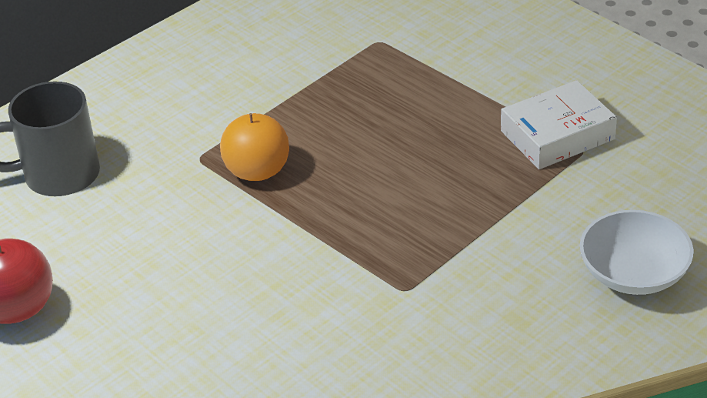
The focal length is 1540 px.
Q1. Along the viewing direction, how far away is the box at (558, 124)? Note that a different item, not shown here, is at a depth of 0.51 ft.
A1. I'd estimate 4.8 ft.

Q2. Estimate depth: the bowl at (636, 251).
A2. About 4.4 ft.

